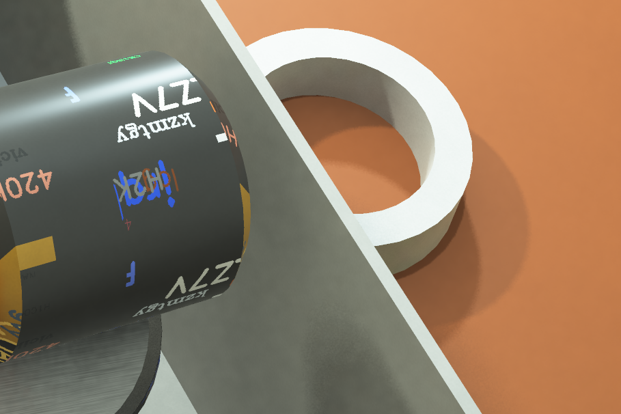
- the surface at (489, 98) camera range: 96.8 centimeters
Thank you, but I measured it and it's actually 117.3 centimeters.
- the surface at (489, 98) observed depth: 117.3 centimeters
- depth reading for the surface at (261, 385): 95.7 centimeters
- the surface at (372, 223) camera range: 107.5 centimeters
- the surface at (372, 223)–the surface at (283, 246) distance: 18.1 centimeters
